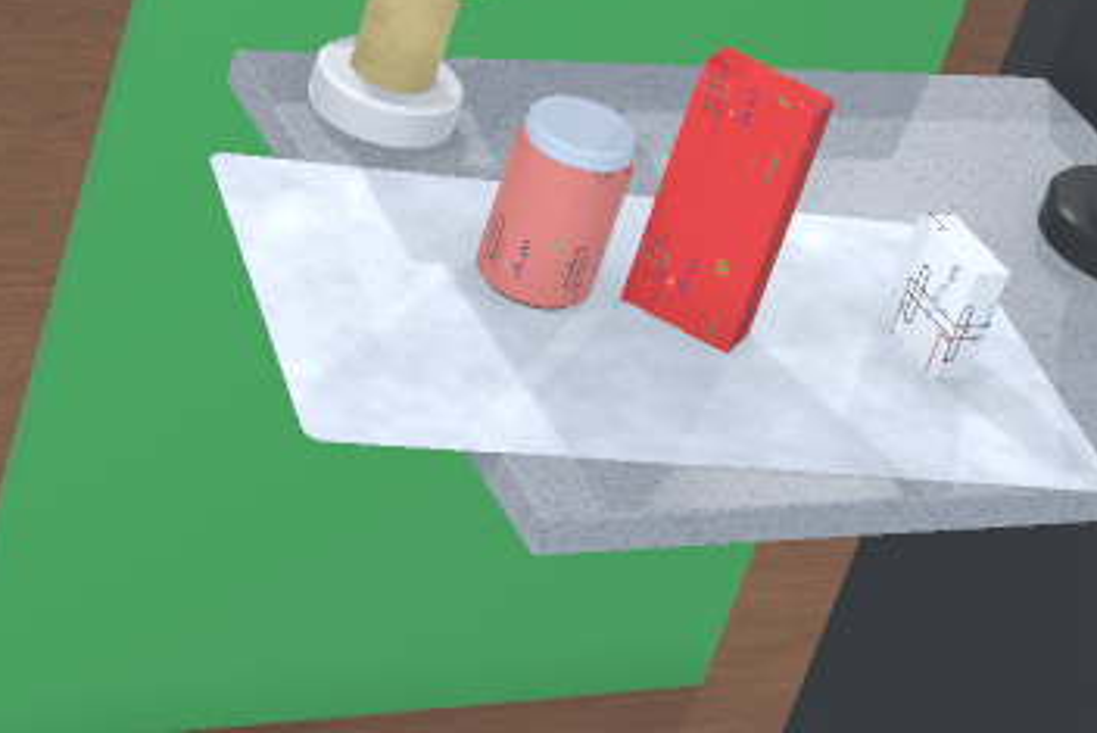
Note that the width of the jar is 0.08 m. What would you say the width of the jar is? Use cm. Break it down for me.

True span ≈ 8.0 cm, as given
No estimate is needed, so the answer is 8.0 cm.
